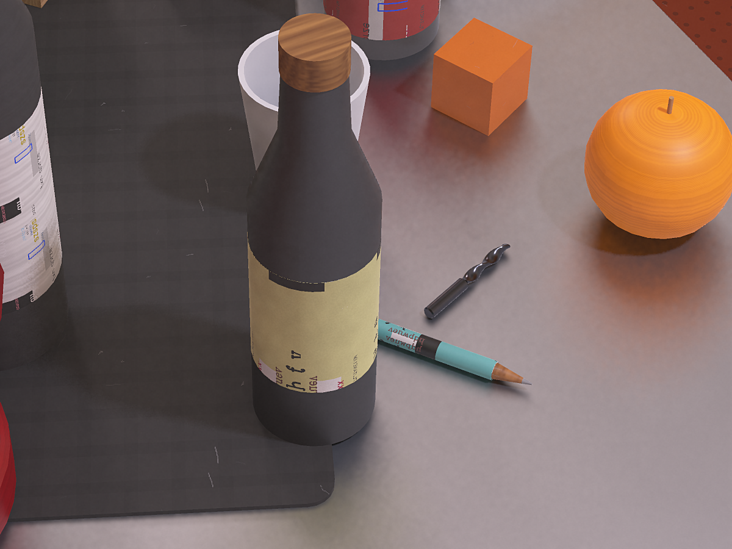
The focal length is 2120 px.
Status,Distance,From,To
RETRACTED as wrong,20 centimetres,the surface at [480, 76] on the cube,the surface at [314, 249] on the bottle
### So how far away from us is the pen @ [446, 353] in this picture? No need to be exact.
Depth: 105 centimetres.

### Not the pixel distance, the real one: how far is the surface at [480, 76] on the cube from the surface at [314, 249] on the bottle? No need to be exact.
26 centimetres or so.

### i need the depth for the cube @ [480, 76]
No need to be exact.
Estimated at 115 centimetres.

